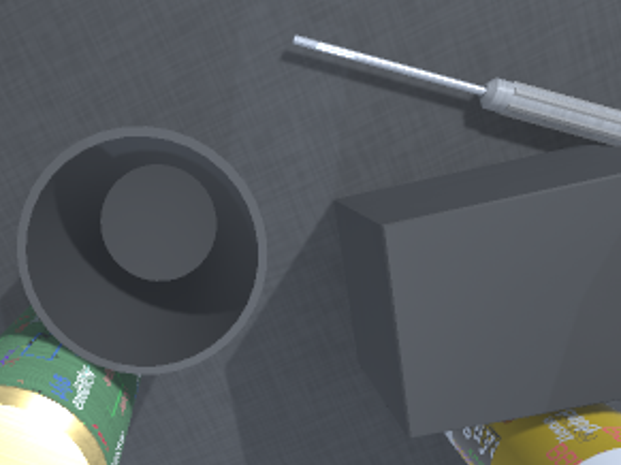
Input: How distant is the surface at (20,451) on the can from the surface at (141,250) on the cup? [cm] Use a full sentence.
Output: Between the surface at (141,250) on the cup and the surface at (20,451) on the can, the distance is 13 centimeters.
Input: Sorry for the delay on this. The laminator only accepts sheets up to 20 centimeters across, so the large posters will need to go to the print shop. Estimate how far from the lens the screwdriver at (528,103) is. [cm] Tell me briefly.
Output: The depth of the screwdriver at (528,103) is 29 centimeters.
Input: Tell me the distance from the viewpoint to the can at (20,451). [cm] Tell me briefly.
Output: The camera depth at the can at (20,451) is 16 centimeters.
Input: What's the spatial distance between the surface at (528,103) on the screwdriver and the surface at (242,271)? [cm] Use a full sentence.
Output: The Euclidean distance from the surface at (528,103) on the screwdriver to the surface at (242,271) measures 14 centimeters.
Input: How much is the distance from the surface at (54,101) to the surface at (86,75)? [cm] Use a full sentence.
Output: As the crow flies, the surface at (54,101) to the surface at (86,75) is 2 centimeters.
